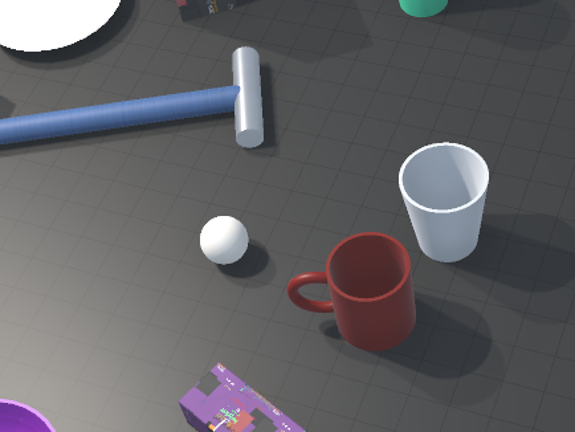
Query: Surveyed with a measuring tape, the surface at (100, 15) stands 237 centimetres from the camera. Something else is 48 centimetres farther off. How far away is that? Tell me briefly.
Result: Going by the figure you gave, it's 285 centimetres.
